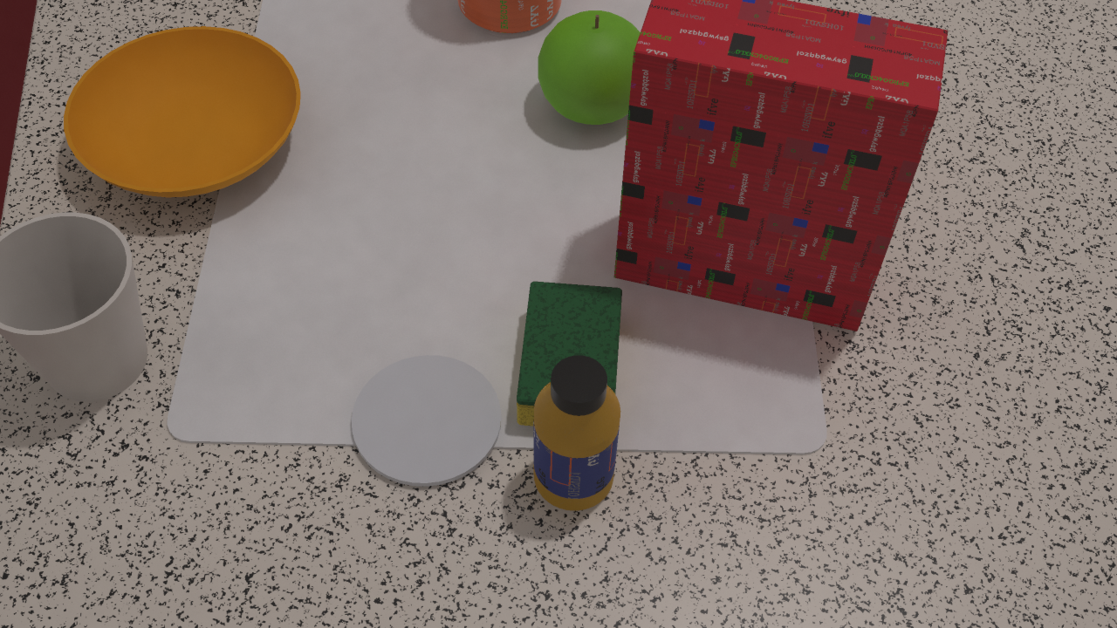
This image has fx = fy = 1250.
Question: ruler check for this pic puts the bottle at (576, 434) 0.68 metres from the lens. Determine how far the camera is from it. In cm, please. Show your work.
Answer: Distance = 68.0 cm (as stated)
There's nothing to calculate: the depth is 68.0 cm.
